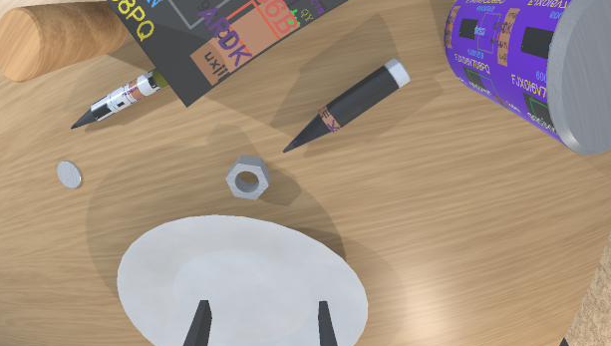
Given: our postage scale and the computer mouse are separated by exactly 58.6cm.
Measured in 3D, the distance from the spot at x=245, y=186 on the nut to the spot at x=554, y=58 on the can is 19.7cm.
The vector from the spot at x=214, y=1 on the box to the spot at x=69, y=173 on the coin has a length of 19.1cm.
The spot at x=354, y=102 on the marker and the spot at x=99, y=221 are 23.1cm apart.
